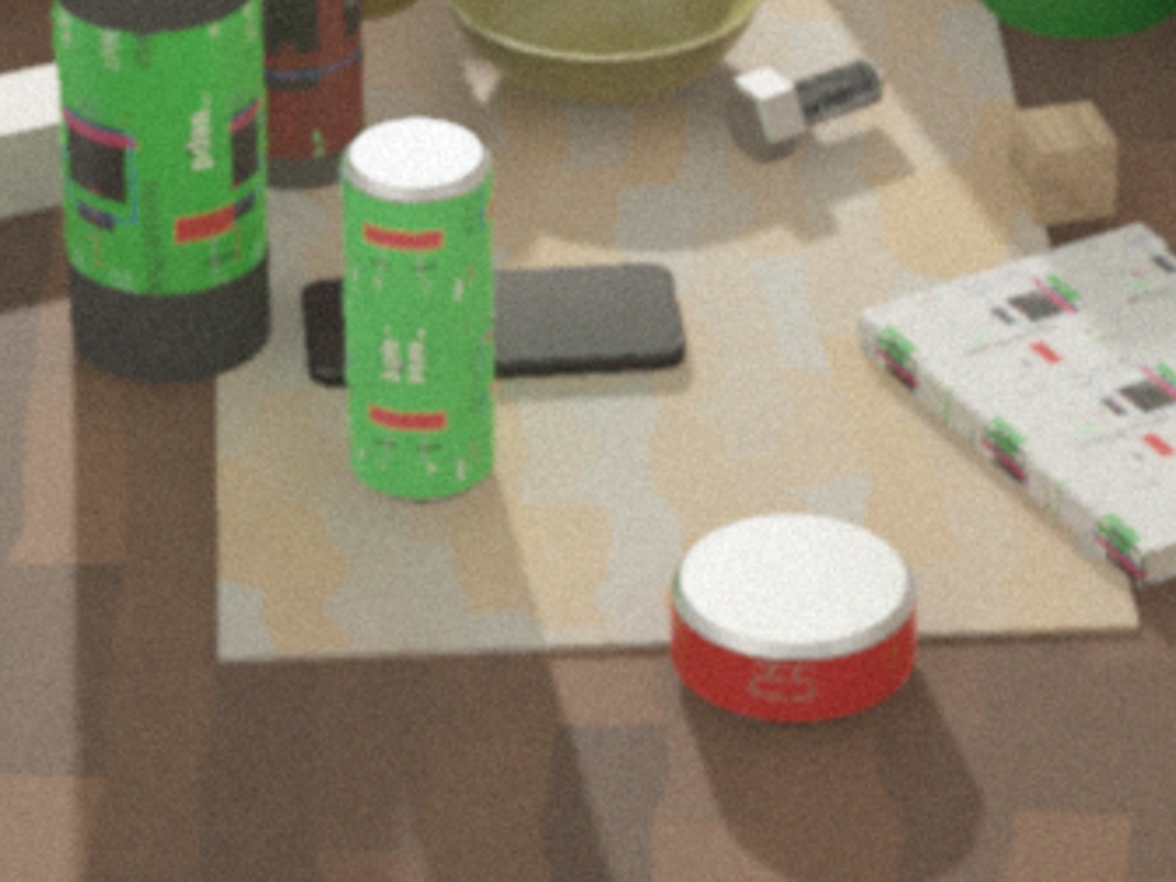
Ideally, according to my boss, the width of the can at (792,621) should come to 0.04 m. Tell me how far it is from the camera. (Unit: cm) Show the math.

Actual size ≈ 8.4 cm
Endpoints: (670, 619), (915, 619)
Apparent size = 915 - 670 = 245 px
Focal length ≈ 6130 px
Distance from the camera = focal length × actual size / apparent size = 6130 × 8.4 / 245 = 210.2 cm
